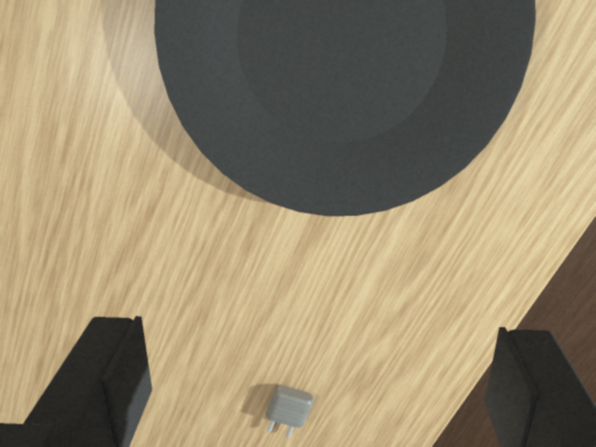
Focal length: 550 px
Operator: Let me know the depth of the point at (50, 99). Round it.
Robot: 0.41 meters
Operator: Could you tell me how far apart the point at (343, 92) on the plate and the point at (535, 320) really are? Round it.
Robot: 1.11 meters
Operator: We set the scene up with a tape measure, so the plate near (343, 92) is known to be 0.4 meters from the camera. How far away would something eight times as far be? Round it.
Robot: 3.2 meters
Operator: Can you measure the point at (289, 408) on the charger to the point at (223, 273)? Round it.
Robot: 0.15 meters
